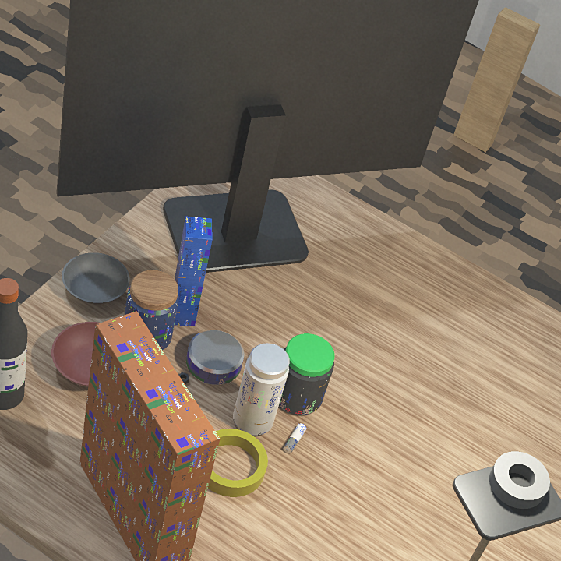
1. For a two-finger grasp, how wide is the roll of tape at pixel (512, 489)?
0.07 m
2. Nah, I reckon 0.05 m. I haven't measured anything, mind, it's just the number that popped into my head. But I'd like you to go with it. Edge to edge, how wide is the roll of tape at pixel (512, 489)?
0.07 m
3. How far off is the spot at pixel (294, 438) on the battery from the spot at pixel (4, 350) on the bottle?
0.44 m
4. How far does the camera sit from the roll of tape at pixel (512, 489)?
1.46 m
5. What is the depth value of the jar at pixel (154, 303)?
1.85 m
